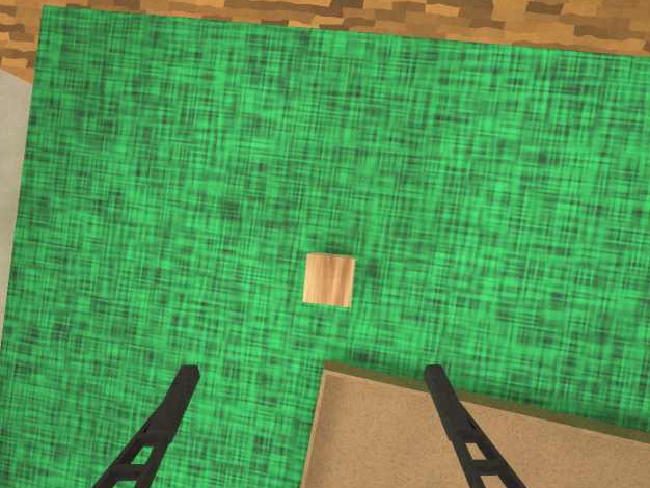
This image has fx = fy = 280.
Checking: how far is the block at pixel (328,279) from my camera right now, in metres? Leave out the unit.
0.137
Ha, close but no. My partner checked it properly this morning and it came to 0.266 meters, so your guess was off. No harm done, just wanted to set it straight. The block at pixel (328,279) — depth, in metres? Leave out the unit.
0.266
